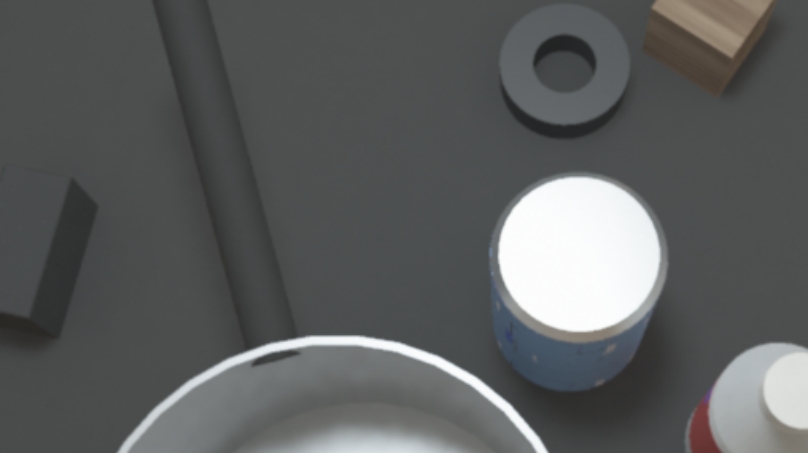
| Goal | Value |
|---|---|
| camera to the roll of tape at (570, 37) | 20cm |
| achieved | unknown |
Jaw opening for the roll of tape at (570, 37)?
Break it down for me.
Depth ≈ 64.9 cm
Edges: (500, 71), (629, 71)
Span in the image = 629 - 500 = 129 px
Focal length ≈ 1290 px
Real span = depth × span in the image / focal length = 64.9 × 129 / 1290 = 6.5 cm
